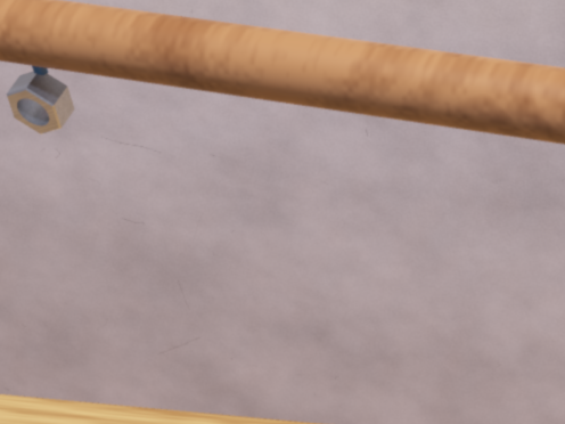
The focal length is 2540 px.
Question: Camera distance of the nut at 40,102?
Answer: 0.435 meters

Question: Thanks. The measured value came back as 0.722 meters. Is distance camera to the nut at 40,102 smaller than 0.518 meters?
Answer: Nope

